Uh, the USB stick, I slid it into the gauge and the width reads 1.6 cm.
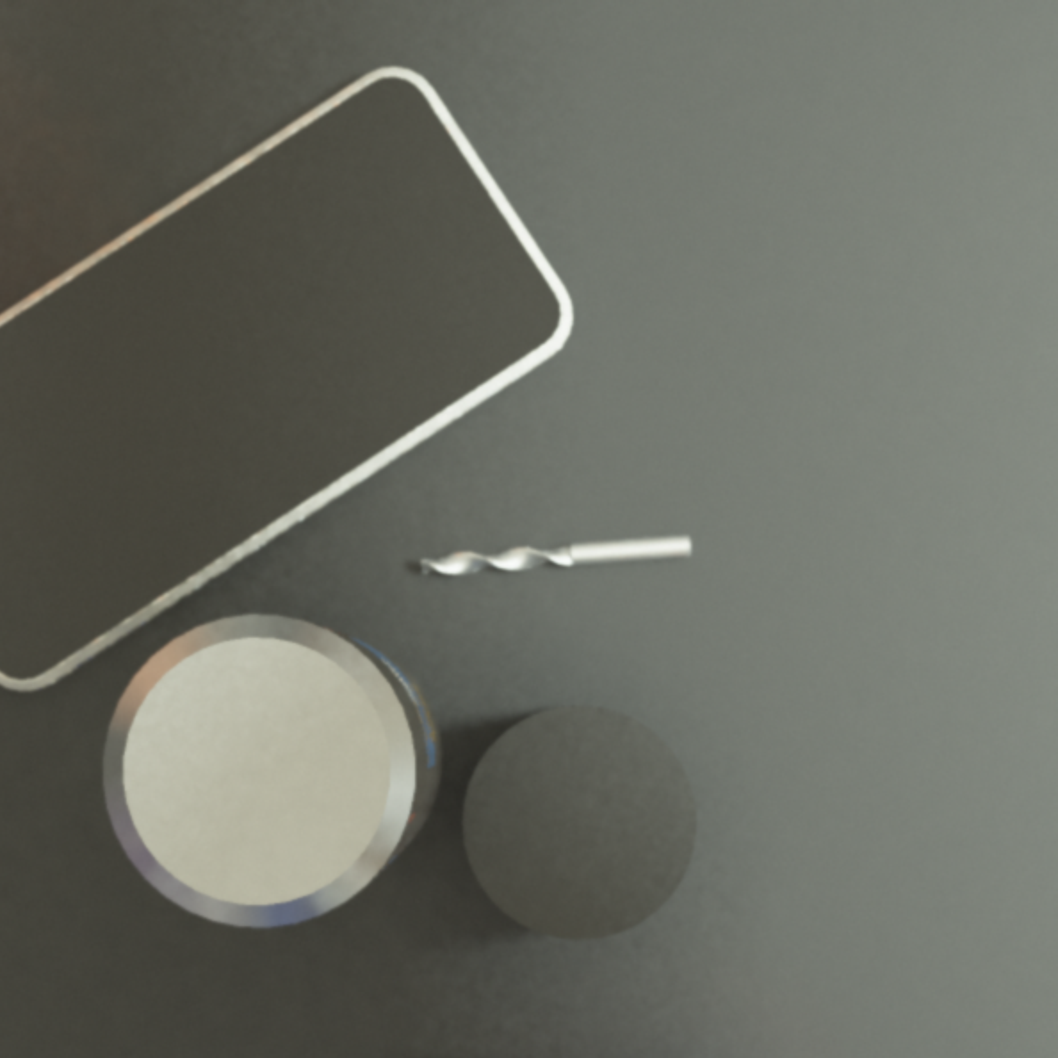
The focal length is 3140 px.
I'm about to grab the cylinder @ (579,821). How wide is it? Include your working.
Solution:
Distance from the camera ≈ 61.9 cm
Endpoints: (463, 822), (695, 822)
Span in the image = 695 - 463 = 232 px
Actual span = distance from the camera * span in the image / focal length = 61.9 * 232 / 3140 = 4.6 cm
